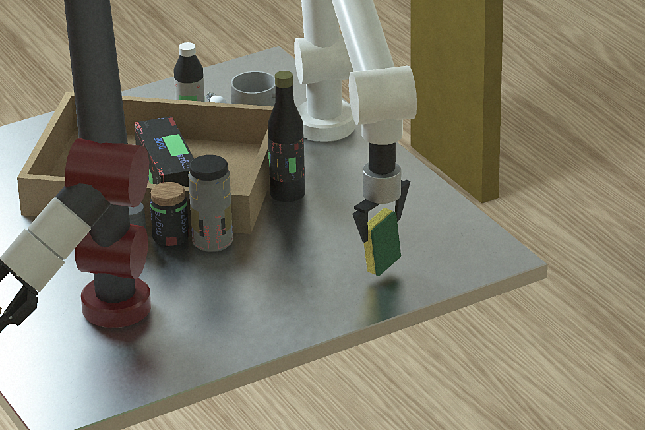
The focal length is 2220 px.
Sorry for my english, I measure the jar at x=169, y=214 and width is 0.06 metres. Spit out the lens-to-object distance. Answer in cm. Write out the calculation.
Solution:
True size = 6.0 cm (as stated)
Endpoints: (151, 215), (187, 213)
Apparent size = √((187 - 151)² + (215 - 213)²) = 36 px
Depth = focal length × true size / apparent size = 2220 × 6.0 / 36 = 370.0 cm
